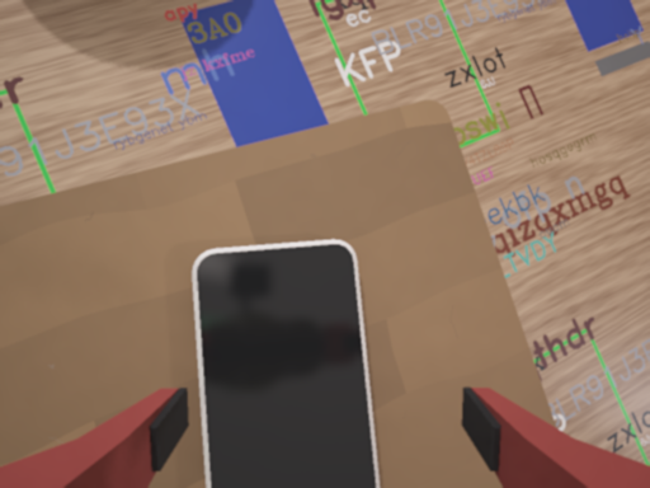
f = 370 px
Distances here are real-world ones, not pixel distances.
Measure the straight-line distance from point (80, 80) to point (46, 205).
5.6 cm.
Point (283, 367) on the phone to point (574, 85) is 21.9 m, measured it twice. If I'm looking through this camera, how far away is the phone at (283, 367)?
15.3 cm.
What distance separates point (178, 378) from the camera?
15.2 cm.
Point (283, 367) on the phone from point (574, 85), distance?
I think there's been a mix-up: it looks like 21.9 cm, not 21.9 m.
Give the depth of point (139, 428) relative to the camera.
8.3 cm.
